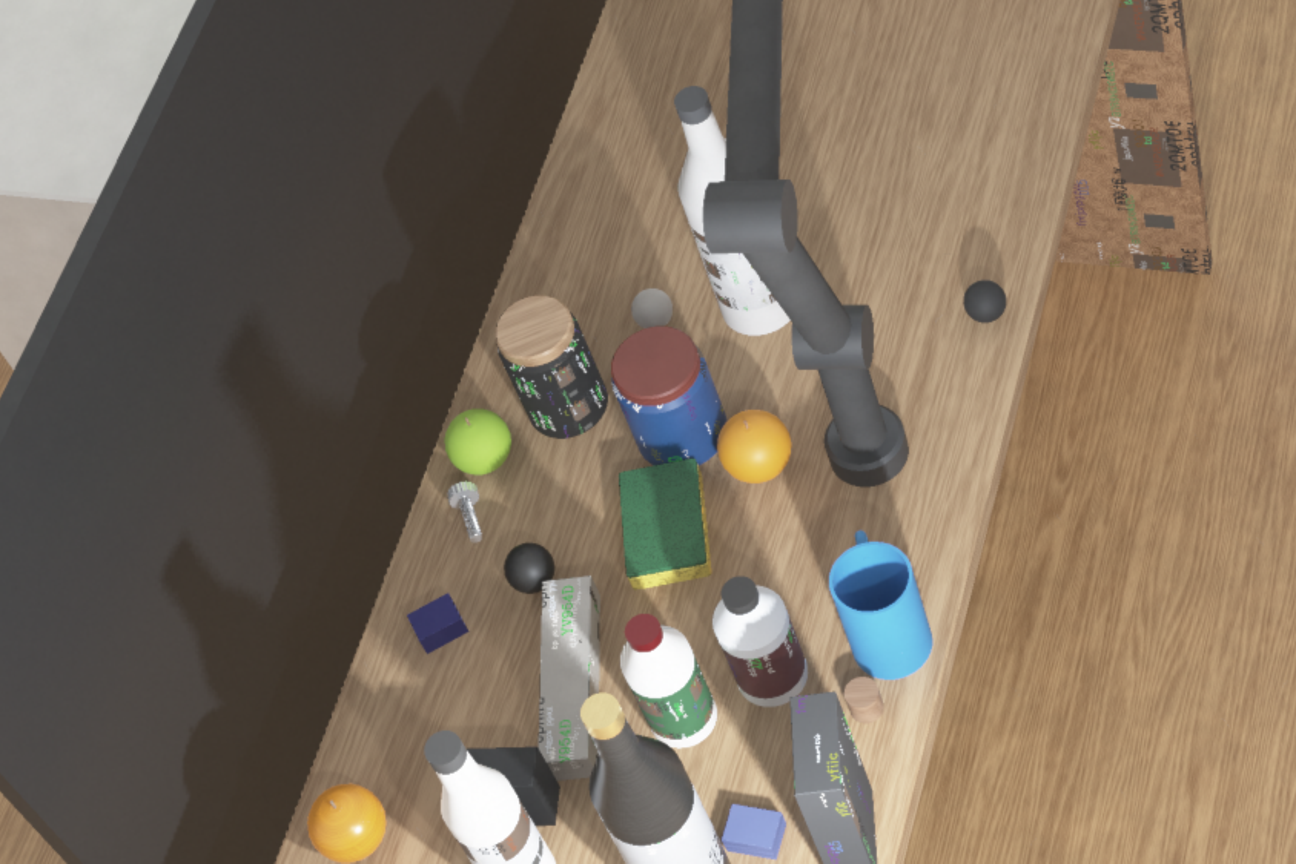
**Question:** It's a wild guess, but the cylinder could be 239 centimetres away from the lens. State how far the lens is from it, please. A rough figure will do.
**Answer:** 228 centimetres.

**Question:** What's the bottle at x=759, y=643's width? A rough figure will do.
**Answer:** 6 centimetres.

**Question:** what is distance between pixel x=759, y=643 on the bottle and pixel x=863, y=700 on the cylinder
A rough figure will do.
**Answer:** 11 centimetres.

